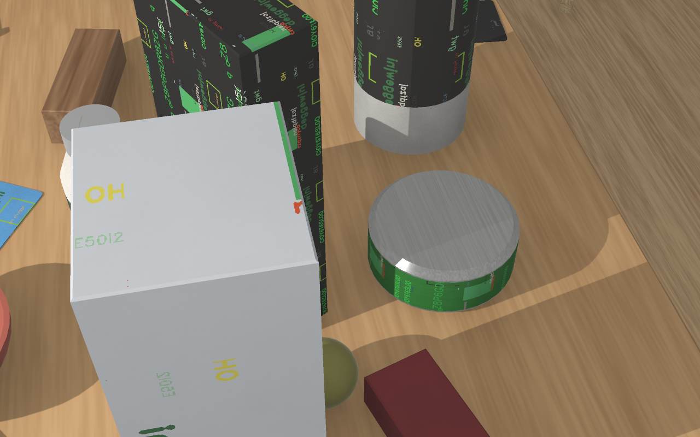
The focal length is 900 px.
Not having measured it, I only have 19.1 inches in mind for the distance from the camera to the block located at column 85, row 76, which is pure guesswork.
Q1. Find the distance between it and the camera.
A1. Maybe 23.7 inches.

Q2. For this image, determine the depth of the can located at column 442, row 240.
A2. The camera is 19.3 inches from the can located at column 442, row 240.

